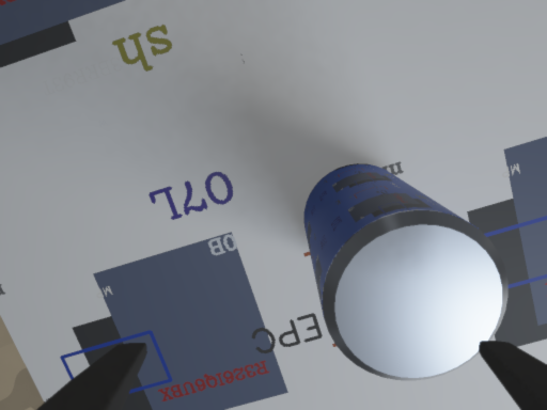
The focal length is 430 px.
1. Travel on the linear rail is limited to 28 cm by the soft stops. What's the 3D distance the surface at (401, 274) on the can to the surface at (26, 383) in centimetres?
approx 28.2 cm
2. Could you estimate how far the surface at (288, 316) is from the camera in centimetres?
The camera is 28.6 cm from the surface at (288, 316).
